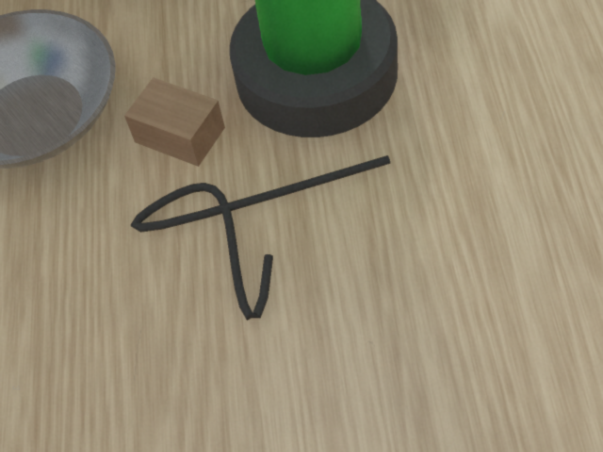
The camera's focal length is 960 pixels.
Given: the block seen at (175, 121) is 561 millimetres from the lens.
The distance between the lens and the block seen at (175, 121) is 561 millimetres.
